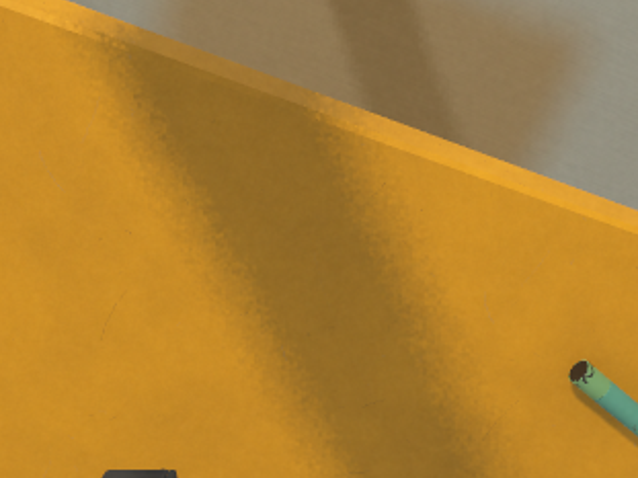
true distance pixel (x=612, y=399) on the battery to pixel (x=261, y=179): 155 mm
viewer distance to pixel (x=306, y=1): 1113 mm
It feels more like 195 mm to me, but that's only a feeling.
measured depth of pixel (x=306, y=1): 1113 mm
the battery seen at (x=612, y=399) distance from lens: 245 mm
